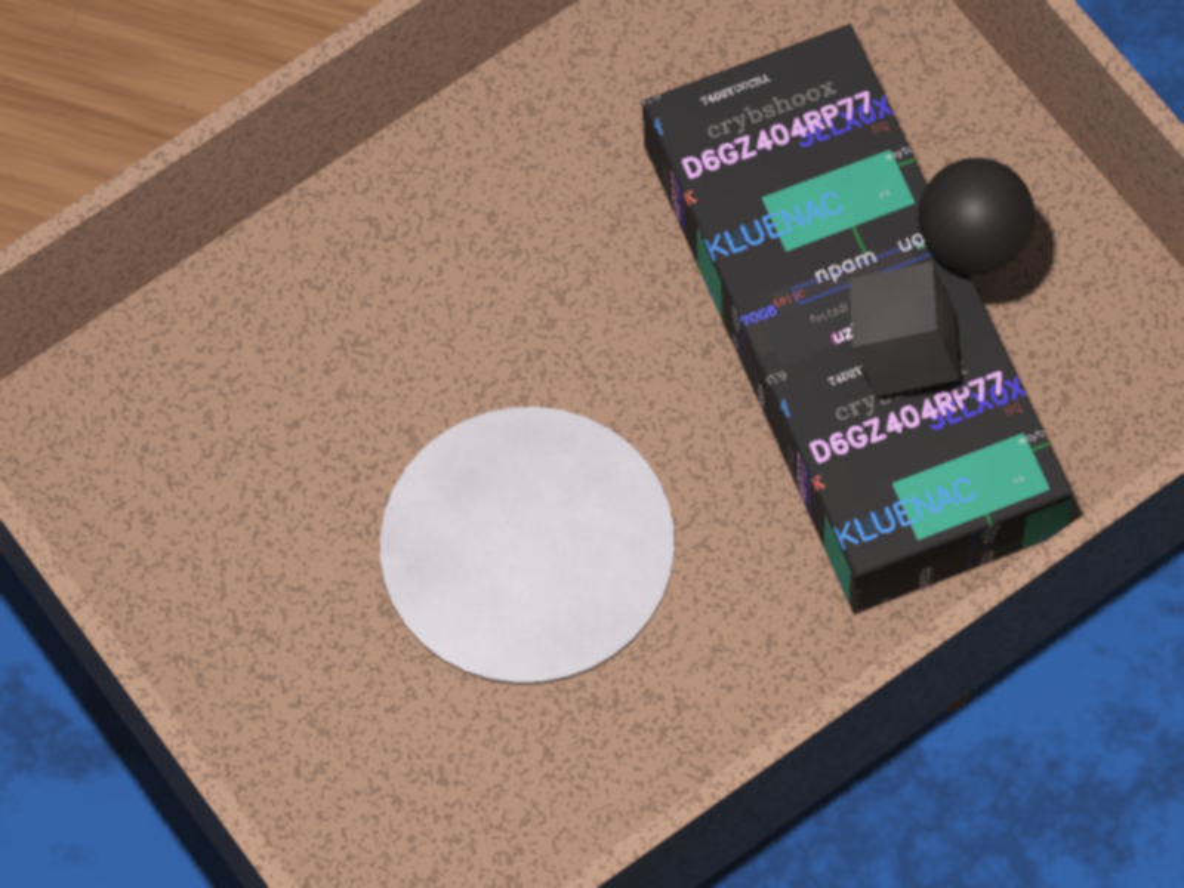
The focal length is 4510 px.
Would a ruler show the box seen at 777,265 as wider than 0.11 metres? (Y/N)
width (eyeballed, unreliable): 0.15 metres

N.

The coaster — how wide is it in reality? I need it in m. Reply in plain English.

The width of the coaster is 0.1 metres.

